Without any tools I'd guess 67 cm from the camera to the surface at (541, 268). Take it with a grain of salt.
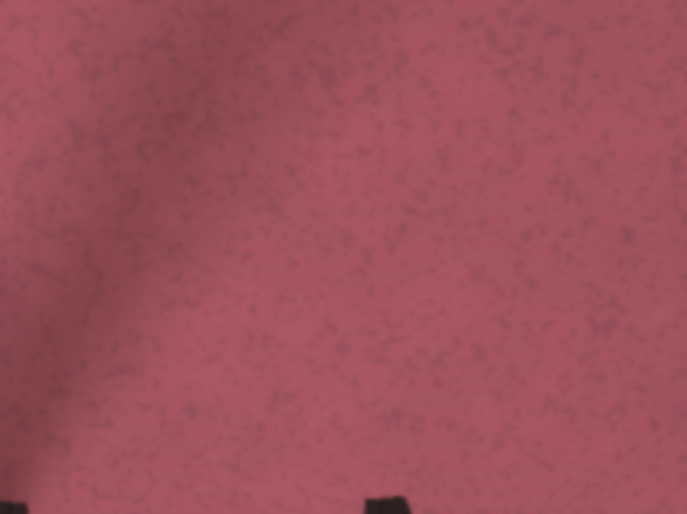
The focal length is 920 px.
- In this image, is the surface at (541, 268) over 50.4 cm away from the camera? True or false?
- False.
